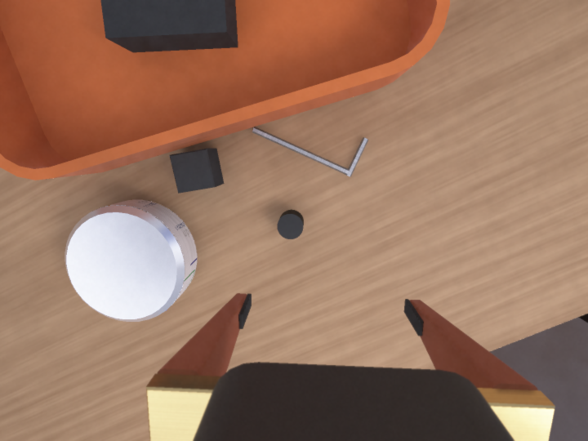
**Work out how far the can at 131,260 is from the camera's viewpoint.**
About 23.6 centimetres

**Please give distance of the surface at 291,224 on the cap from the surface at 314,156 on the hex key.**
About 5.1 centimetres

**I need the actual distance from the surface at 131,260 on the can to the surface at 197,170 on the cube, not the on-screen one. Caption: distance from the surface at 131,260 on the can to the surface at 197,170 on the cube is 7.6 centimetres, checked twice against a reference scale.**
7.6 centimetres

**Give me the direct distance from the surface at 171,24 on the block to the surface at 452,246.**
About 23.7 centimetres

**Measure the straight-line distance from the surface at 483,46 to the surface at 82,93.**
About 27.5 centimetres

